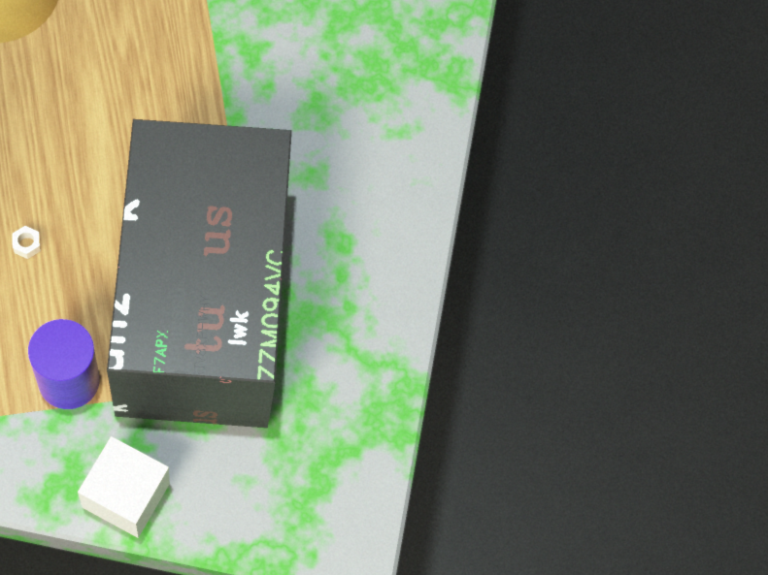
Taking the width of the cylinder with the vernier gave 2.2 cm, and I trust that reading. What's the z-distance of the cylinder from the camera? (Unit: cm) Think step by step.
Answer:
Real size ≈ 2.2 cm, as given
Opposite edges: (34, 373), (94, 355)
Size in the image = √((94 - 34)² + (373 - 355)²) = 63 px
Focal length ≈ 1450 px
Depth = focal length · real size / size in the image = 1450 · 2.2 / 63 = 50.6 cm
